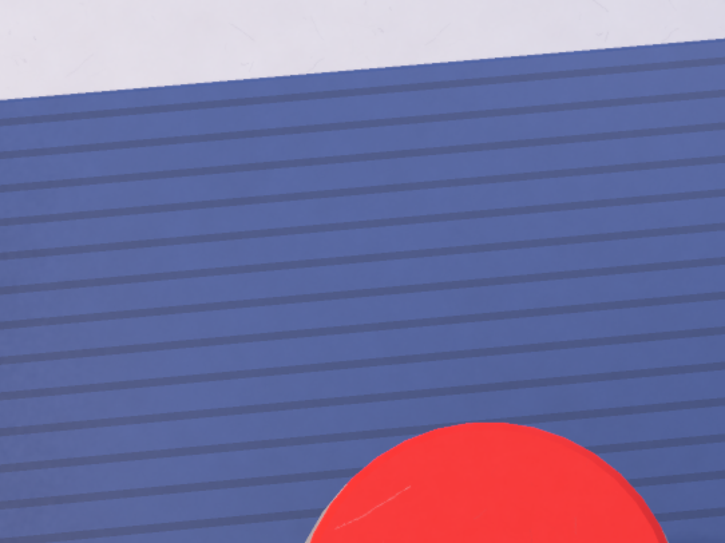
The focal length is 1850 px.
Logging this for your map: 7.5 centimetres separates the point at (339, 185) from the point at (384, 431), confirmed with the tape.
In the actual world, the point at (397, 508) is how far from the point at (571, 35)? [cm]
91.6 centimeters
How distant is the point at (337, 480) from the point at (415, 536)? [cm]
15.3 centimeters
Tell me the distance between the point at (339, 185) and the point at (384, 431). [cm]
7.5 centimeters
